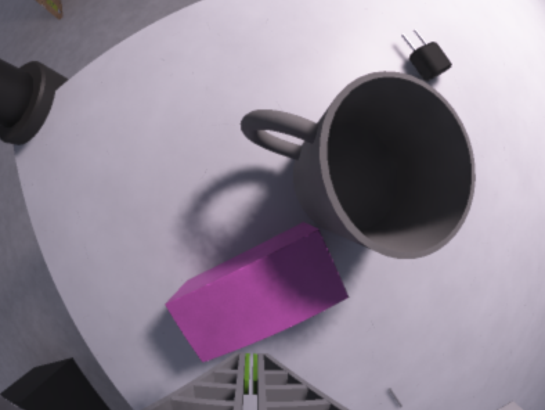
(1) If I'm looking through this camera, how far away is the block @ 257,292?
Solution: Around 13.1 cm.
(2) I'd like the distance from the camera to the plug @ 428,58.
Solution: Around 16.4 cm.
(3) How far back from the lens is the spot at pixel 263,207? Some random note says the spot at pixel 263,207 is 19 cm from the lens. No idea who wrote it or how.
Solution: Around 18.1 cm.
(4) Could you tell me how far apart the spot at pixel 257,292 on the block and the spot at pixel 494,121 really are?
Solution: Around 28.5 cm.
